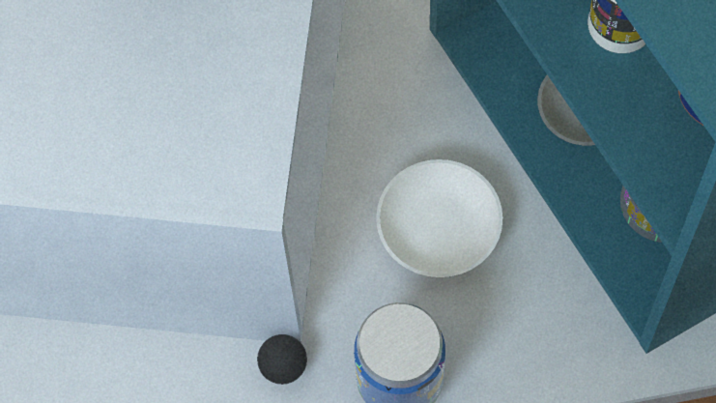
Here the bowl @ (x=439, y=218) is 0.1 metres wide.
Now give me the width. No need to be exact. 0.1 metres
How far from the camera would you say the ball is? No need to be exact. 1.4 metres
